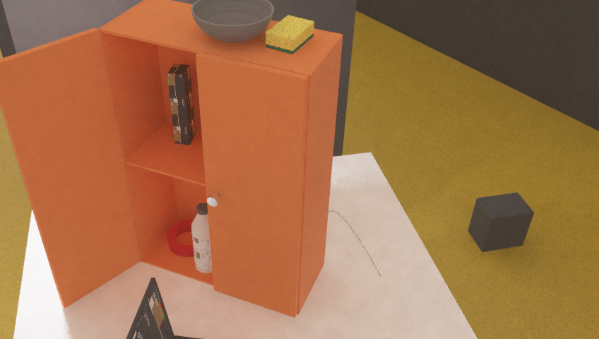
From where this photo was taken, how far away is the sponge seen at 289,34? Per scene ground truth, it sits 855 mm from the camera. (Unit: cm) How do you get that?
Distance from the camera ≈ 85.5 cm (given)
Answer: 85.5 cm
